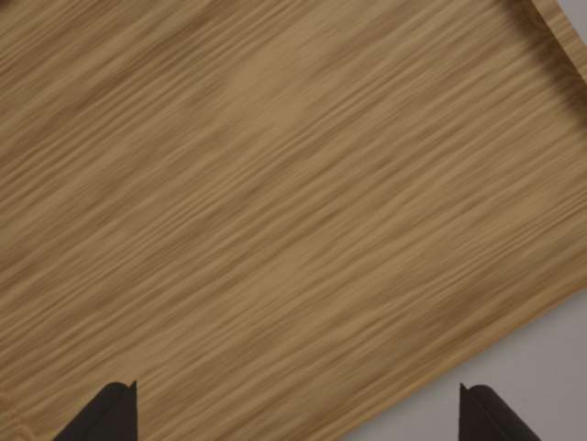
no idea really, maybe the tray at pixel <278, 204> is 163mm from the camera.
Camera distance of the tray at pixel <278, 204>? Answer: Maybe 199mm.
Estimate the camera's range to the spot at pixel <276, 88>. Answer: The camera is 196mm from the spot at pixel <276, 88>.
